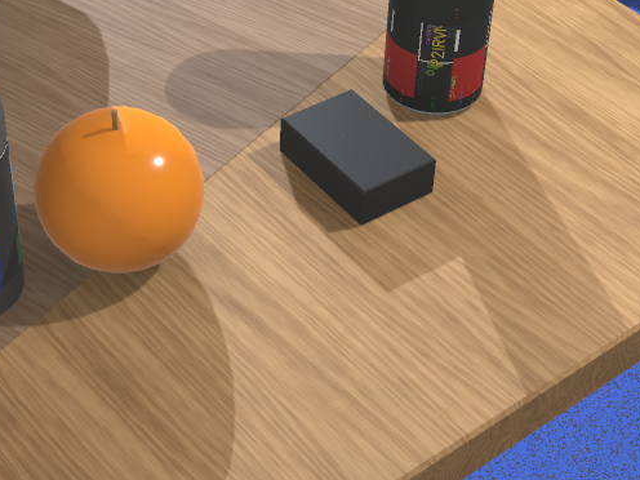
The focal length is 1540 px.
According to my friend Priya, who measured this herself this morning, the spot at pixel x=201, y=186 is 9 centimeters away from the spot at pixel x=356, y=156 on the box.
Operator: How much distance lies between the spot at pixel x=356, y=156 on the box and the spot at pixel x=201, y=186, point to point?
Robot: 9 centimeters
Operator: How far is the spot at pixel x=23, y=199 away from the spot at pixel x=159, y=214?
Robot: 11 centimeters
